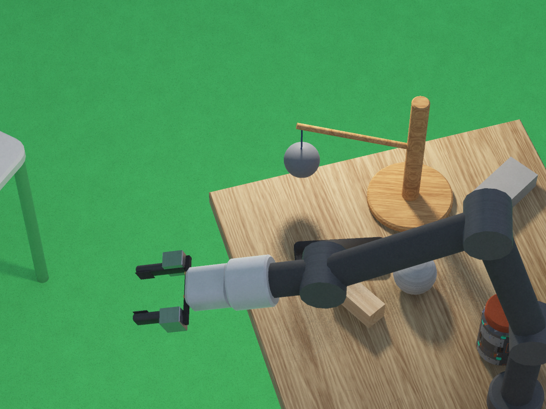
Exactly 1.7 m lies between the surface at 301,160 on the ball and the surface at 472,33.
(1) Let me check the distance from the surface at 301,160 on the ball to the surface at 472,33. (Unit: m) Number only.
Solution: 1.7
